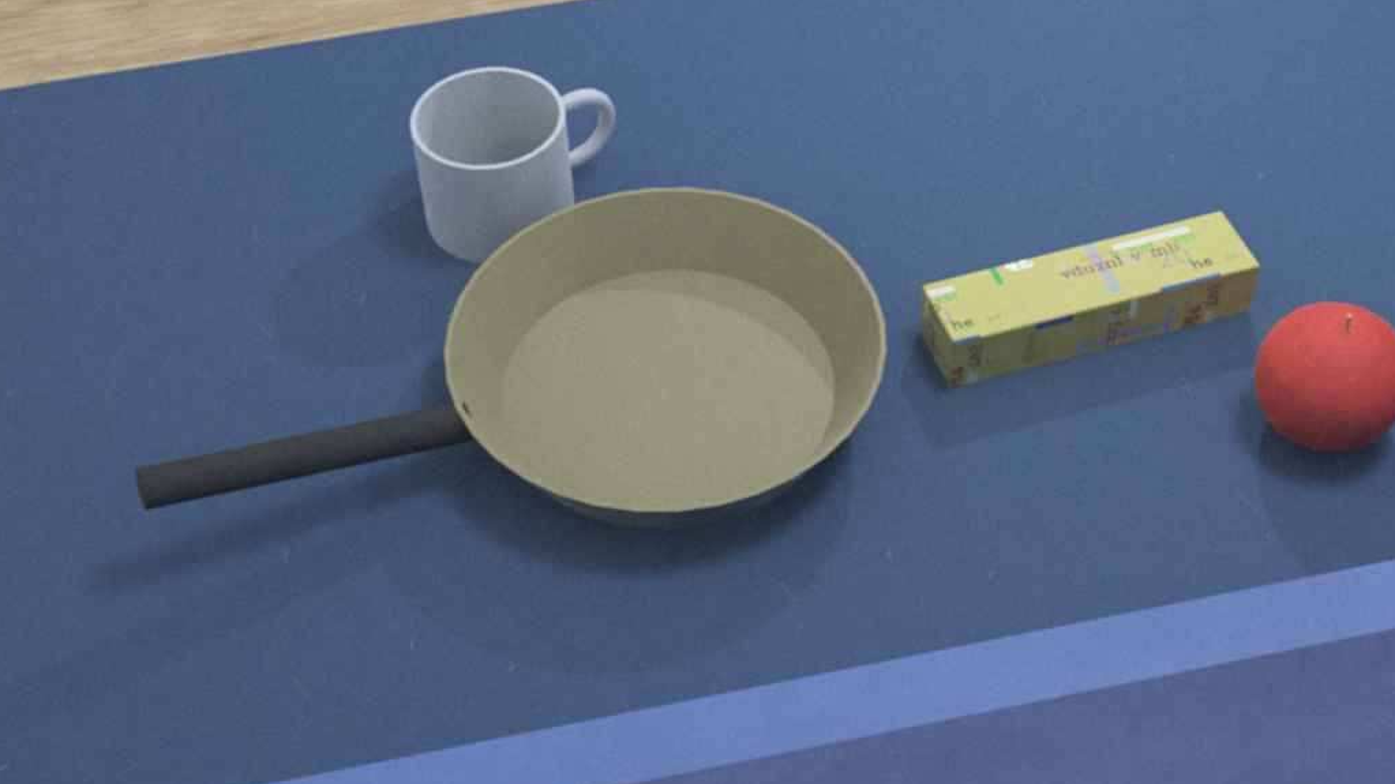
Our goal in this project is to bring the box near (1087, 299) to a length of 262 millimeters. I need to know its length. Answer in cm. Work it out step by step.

Distance from the camera: about 116.2 cm
Endpoints: (924, 340), (1254, 257)
Span in the image = sqrt((1254 - 924)^2 + (340 - 257)^2) = 340 px
Focal length: about 2070 px
Actual span = distance from the camera * span in the image / focal length = 116.2 * 340 / 2070 = 19.1 cm
